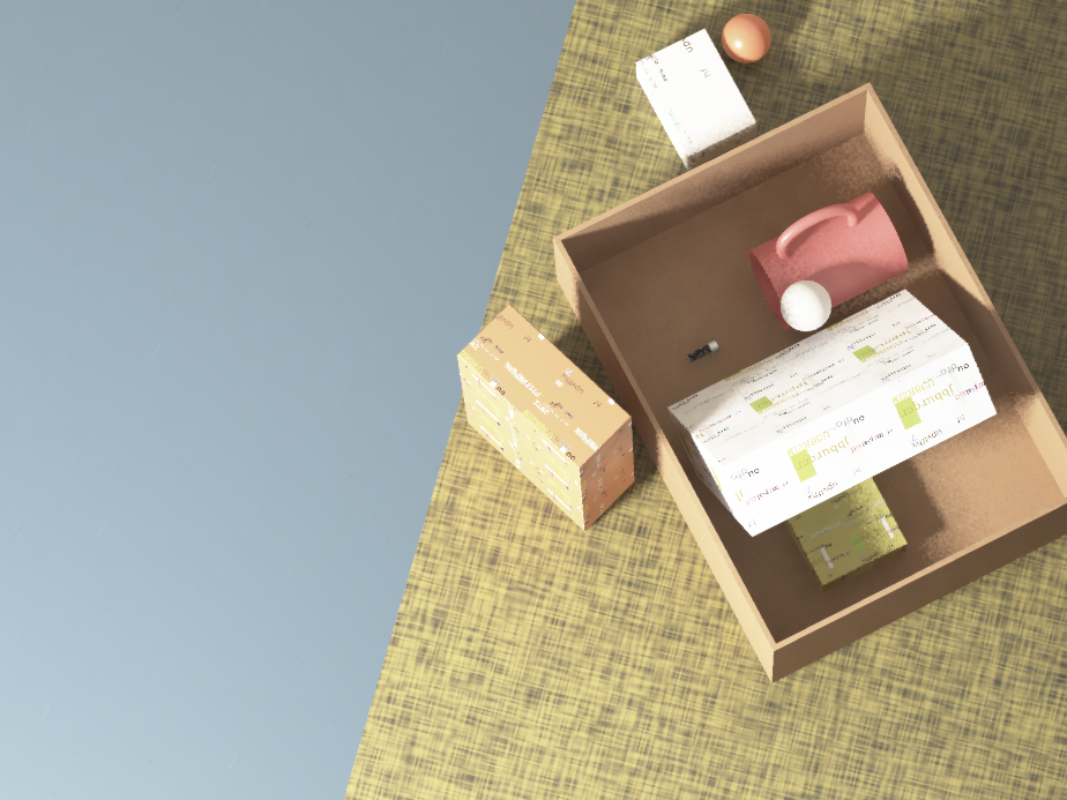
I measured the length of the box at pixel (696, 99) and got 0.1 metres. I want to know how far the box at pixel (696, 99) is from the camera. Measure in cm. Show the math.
Real size: about 10.0 cm, as given
Edge pixels: (667, 46), (725, 152)
Size in pixels = sqrt((725 - 667)^2 + (152 - 46)^2) = 121 px
Focal length: about 5520 px
Distance from the camera = focal length * real size / size in pixels = 5520 * 10.0 / 121 = 456.2 cm
